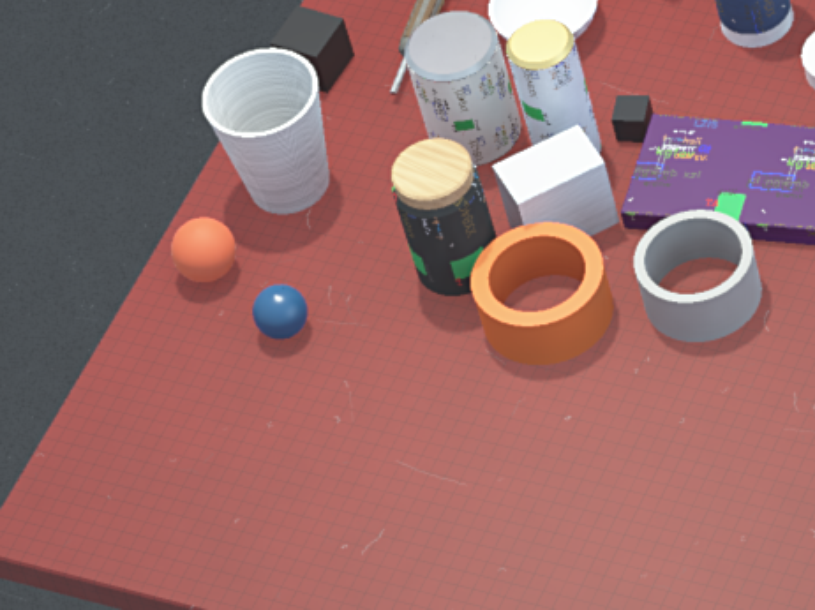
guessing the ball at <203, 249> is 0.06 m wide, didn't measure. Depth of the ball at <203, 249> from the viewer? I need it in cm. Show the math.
Actual size ≈ 4.9 cm
Endpoints: (171, 250), (235, 250)
Size in the image = 235 − 171 = 64 px
Focal length ≈ 5010 px
Depth = focal length × actual size / size in the image = 5010 × 4.9 / 64 = 383.6 cm
